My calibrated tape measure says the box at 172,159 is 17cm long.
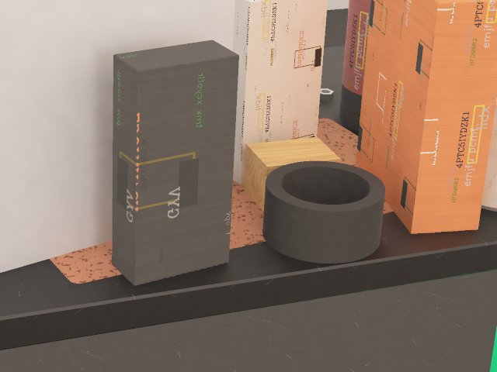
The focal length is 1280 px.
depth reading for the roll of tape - 95.9cm
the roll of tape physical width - 9.1cm
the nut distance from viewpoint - 128.3cm
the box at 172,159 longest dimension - 17cm
